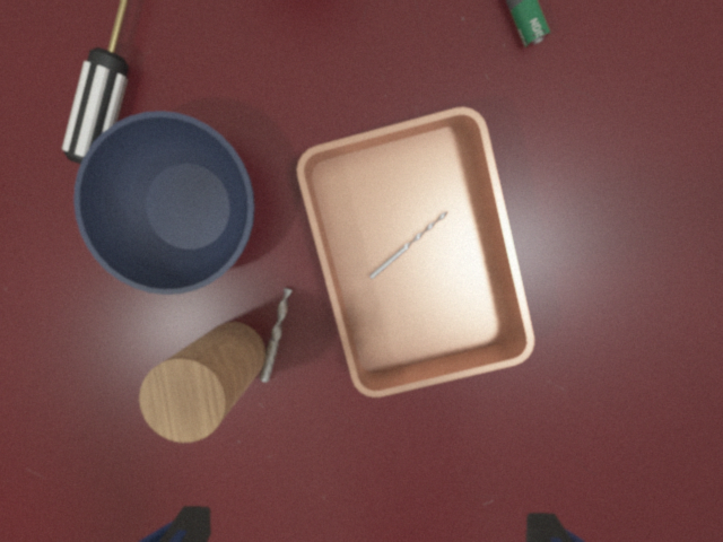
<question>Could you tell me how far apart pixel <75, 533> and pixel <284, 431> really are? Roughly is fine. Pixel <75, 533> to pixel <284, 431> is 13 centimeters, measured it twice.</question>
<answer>It comes to 13 centimeters.</answer>
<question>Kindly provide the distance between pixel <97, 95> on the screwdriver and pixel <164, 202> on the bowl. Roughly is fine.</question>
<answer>5 centimeters</answer>
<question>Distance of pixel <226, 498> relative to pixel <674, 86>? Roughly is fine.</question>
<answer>It comes to 30 centimeters.</answer>
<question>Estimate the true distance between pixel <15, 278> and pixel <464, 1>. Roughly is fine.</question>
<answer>I get 26 centimeters.</answer>
